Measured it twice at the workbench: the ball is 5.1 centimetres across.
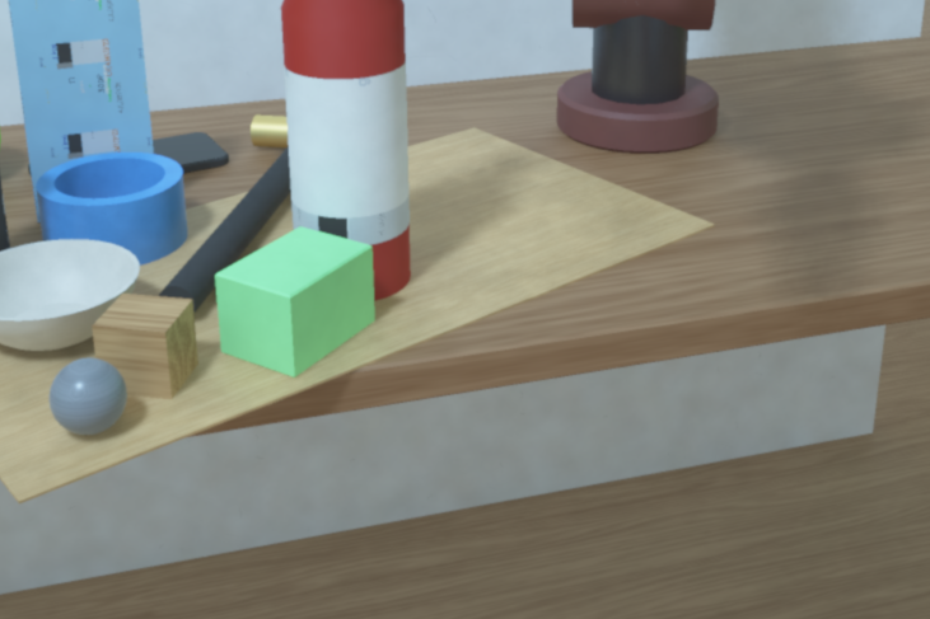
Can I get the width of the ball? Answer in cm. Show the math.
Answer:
Actual span = 5.1 cm (your figure)
Answer: 5.1 cm
